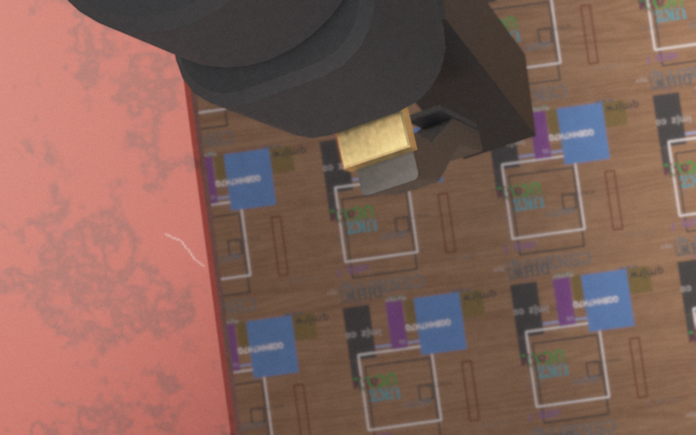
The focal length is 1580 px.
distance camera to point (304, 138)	1.43 m
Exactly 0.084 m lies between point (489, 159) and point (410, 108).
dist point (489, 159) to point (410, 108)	0.084 m
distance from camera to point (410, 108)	1.426 m
